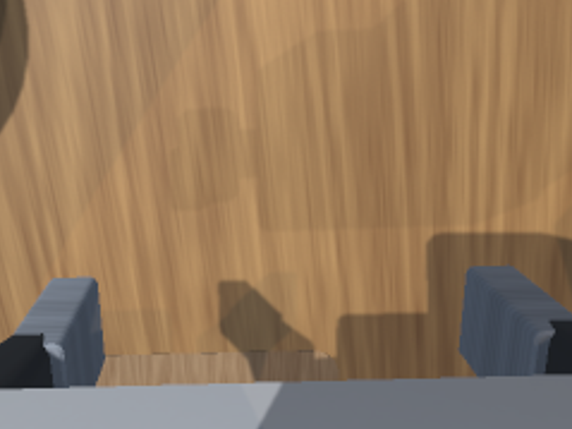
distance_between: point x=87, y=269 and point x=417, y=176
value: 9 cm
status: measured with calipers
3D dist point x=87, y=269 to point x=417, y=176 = 9 cm.
